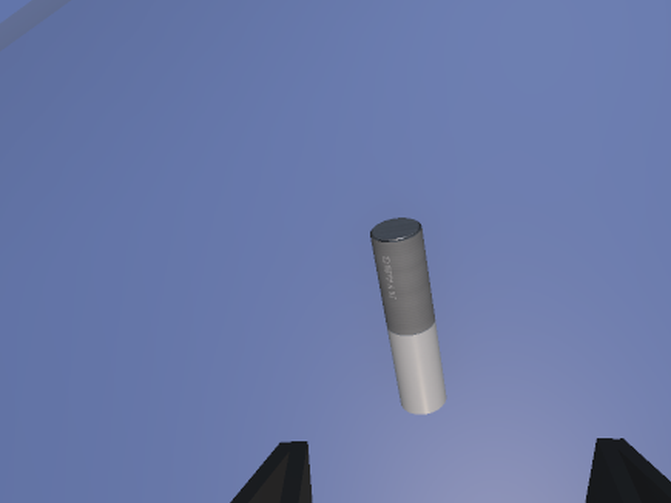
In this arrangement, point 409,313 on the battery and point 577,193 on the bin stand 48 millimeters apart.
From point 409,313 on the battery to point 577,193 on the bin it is 48 millimeters.
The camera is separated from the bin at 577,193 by 175 millimeters.
